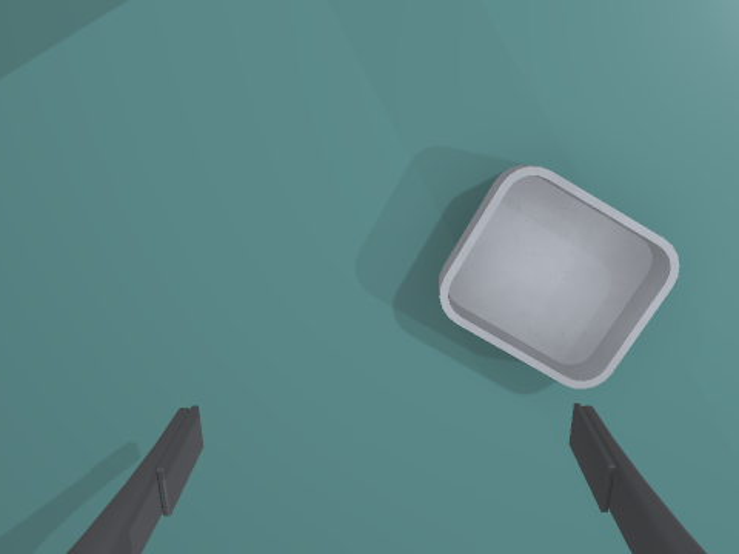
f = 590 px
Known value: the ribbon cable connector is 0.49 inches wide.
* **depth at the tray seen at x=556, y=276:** 13.6 inches.
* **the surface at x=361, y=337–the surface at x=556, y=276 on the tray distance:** 4.9 inches.
